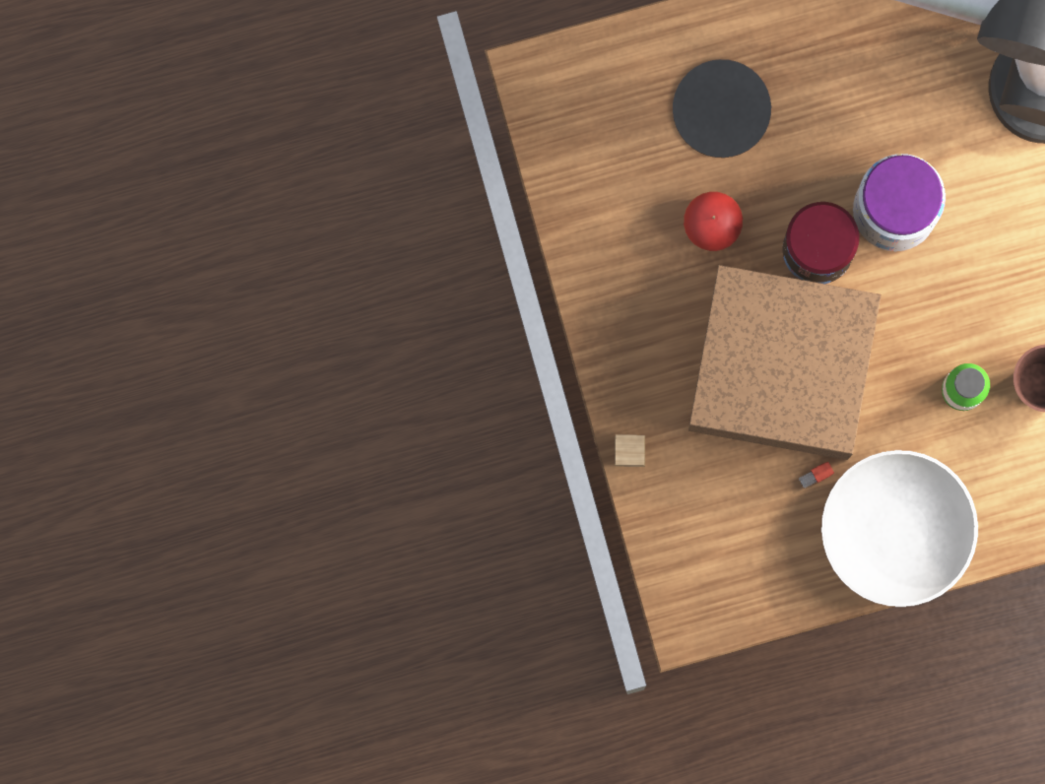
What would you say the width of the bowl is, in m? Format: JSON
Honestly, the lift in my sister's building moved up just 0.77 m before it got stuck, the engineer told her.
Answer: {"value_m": 0.16}
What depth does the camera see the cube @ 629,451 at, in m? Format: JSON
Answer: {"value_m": 4.19}
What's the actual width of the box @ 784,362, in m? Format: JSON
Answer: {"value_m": 0.17}
